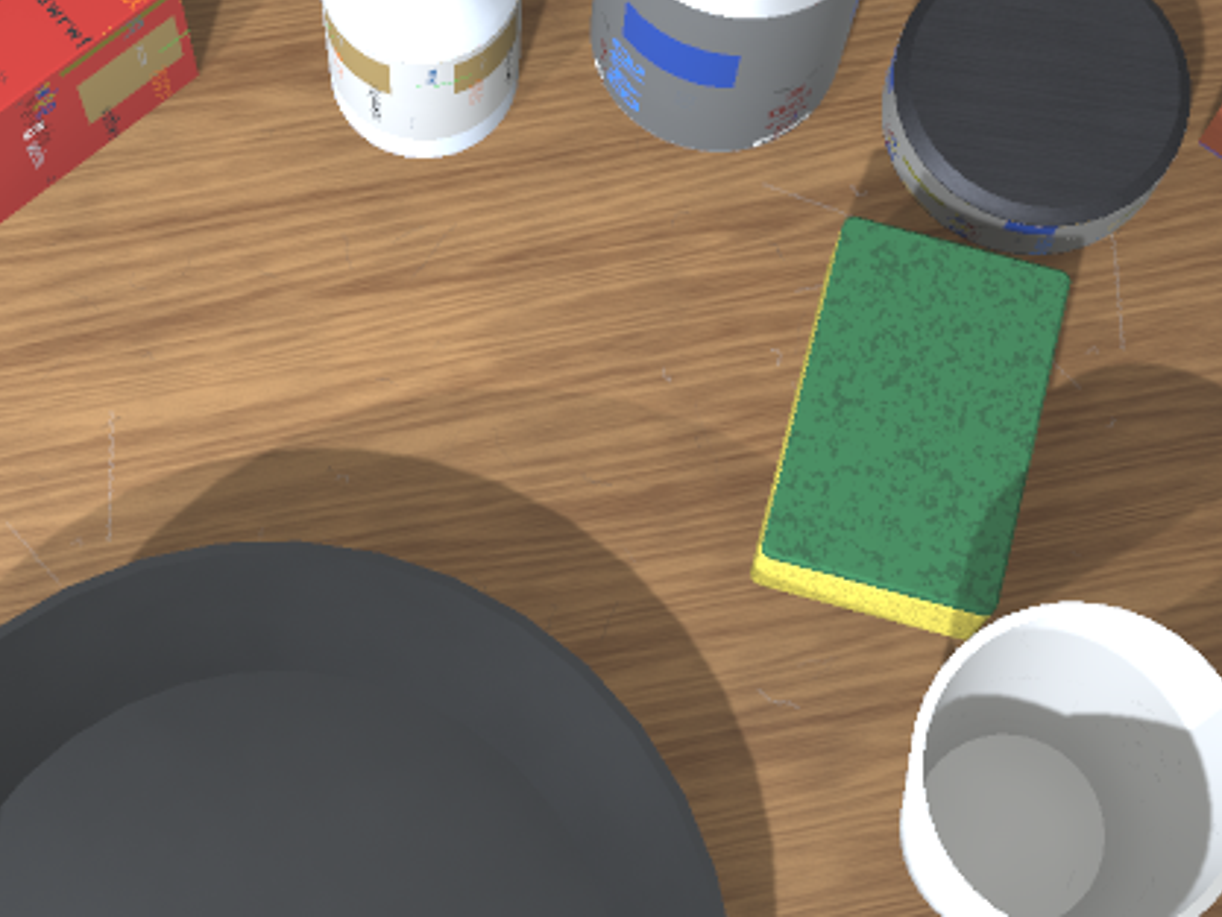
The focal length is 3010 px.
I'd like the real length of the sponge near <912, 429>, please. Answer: Roughly 10.4 cm
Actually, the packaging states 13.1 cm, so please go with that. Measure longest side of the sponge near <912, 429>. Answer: 13.1 cm
